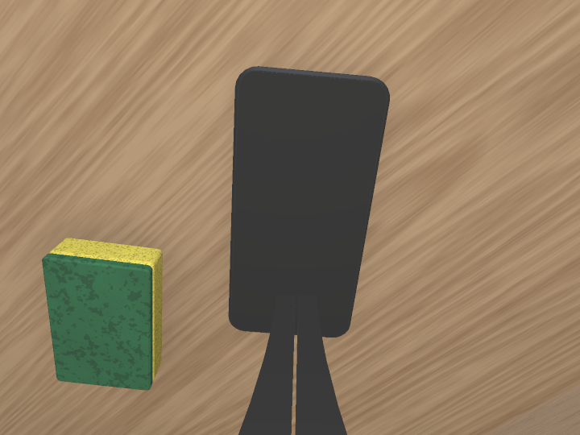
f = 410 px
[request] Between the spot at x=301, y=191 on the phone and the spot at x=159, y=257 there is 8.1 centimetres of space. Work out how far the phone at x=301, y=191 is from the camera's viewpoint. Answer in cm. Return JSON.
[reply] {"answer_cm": 19.3}
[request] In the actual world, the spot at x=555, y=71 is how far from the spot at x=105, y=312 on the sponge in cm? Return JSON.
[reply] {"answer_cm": 23.7}
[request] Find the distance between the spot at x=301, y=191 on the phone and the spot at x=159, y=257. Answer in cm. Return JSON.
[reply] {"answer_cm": 8.1}
